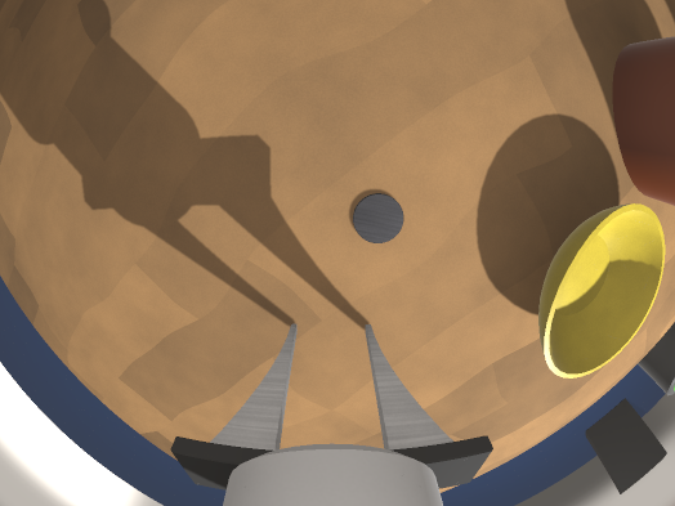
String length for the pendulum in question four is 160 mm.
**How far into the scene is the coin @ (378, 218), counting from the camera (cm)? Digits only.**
12

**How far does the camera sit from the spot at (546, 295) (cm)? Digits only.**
10.4

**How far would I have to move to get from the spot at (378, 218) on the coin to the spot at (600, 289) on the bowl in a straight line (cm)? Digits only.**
15.1

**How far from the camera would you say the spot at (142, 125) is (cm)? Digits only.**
10.7

